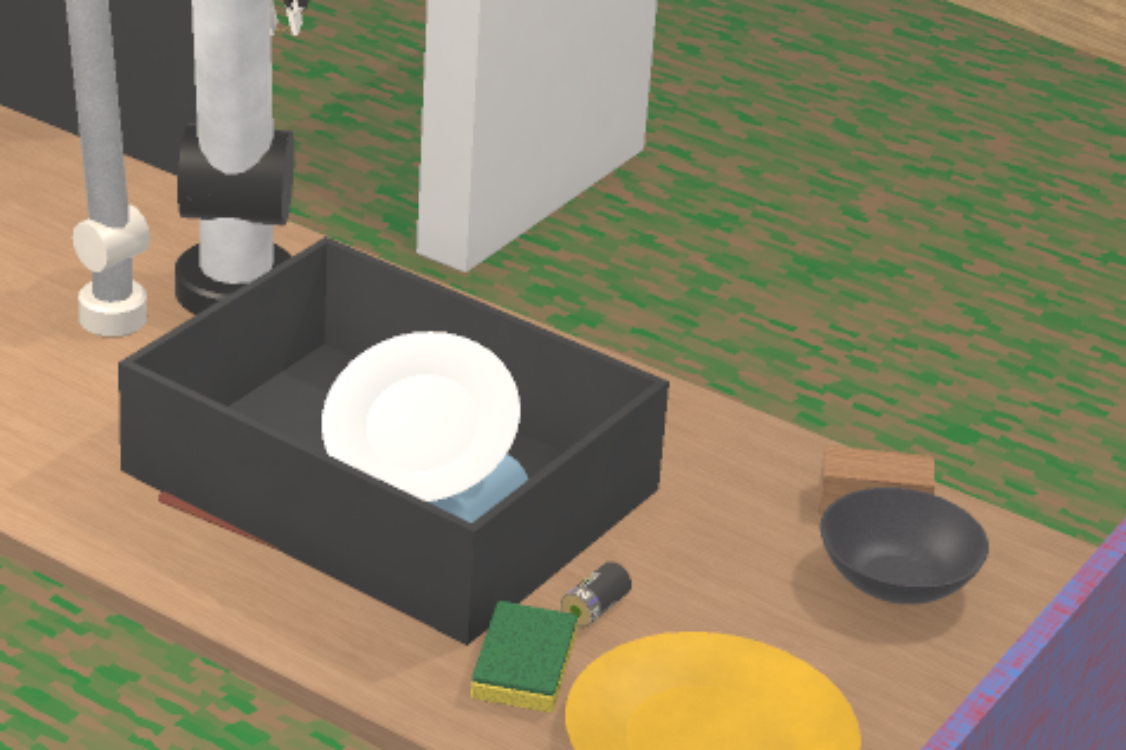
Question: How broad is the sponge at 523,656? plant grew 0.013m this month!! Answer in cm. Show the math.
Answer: Distance ≈ 229.0 cm
Edge pixels: (483, 648), (566, 664)
Apparent size = √((566 − 483)² + (664 − 648)²) = 85 px
Focal length ≈ 2740 px
Real size = distance × apparent size / focal length = 229.0 × 85 / 2740 = 7.1 cm
